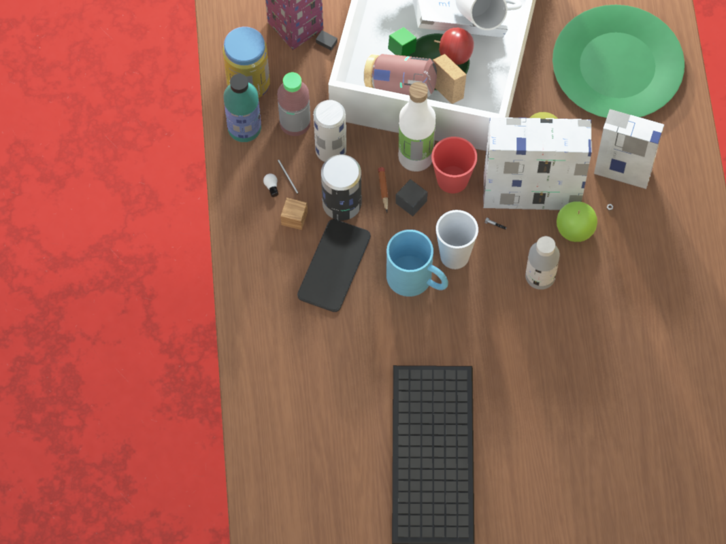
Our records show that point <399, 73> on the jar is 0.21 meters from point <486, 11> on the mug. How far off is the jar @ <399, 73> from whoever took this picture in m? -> 3.48
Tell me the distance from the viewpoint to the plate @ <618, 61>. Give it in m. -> 3.61
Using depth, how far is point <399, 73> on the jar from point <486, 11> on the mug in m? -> 0.21
